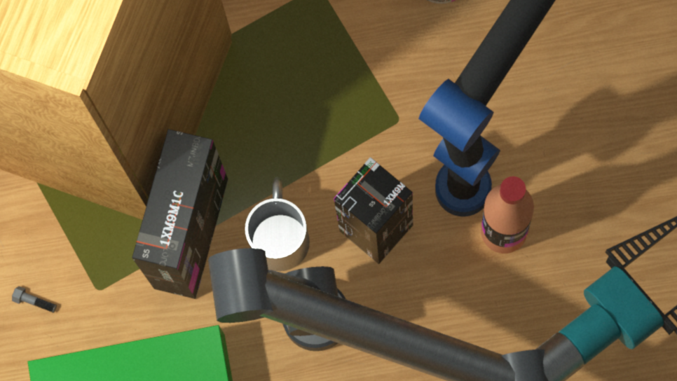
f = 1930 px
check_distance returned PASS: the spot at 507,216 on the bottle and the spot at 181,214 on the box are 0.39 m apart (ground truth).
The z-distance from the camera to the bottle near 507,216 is 2.31 m.
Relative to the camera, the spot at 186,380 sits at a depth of 2.37 m.
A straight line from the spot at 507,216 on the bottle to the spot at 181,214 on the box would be 0.39 m long.
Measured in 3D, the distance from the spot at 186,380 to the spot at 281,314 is 0.25 m.
